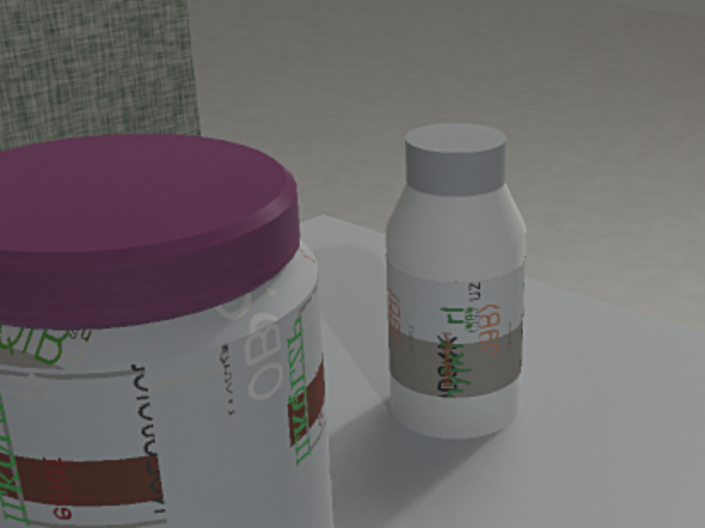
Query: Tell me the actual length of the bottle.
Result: ~9.7 cm
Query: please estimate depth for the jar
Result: ~21 cm
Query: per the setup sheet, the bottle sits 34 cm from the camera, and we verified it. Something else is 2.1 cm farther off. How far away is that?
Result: 36.1 cm
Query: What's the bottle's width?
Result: ~4.2 cm
